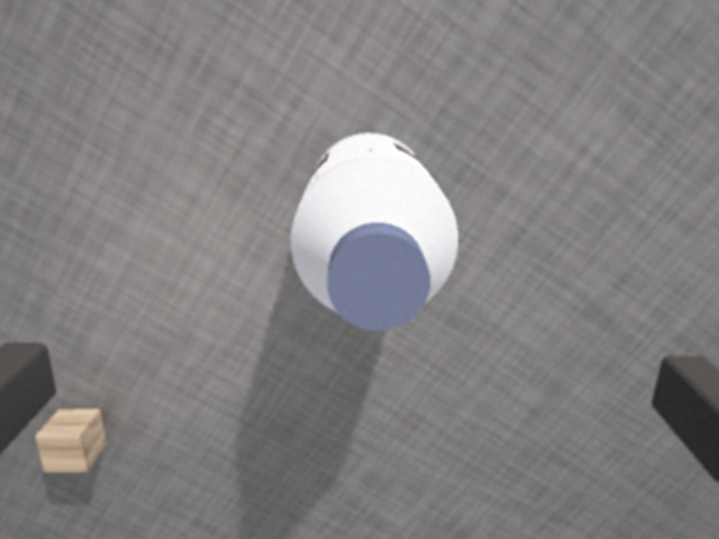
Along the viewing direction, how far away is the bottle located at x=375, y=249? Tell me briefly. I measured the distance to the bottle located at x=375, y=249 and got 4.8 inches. The bottle located at x=375, y=249 sits 4.8 inches from the camera.
